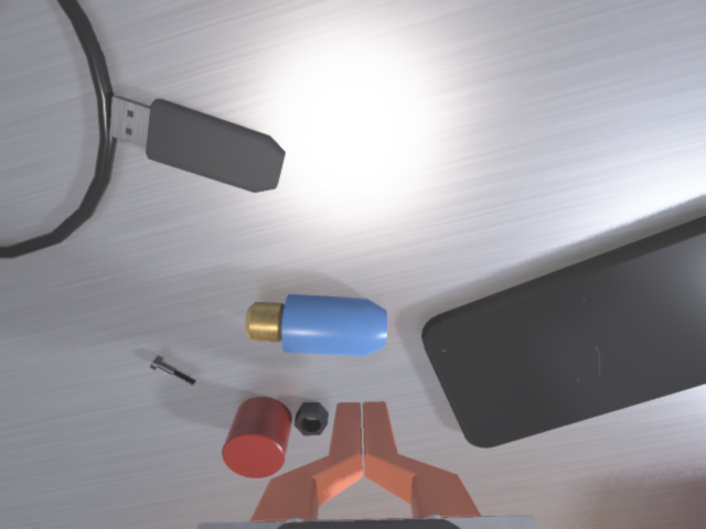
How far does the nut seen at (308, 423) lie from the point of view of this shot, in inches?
6.7
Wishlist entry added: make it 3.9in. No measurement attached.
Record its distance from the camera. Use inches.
6.7
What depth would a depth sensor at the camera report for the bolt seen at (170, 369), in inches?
6.1
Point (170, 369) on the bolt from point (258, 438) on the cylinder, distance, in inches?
1.8
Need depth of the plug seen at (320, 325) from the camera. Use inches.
5
